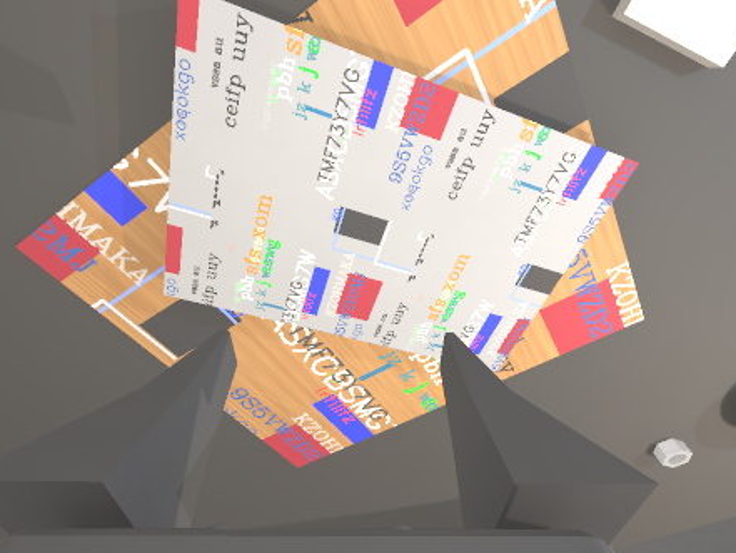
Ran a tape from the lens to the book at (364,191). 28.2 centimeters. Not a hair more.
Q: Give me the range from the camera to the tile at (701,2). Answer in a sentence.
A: The tile at (701,2) sits 24.1 centimeters from the camera.
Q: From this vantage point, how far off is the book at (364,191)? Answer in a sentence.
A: Measured from the camera, the book at (364,191) is 28.2 centimeters away.
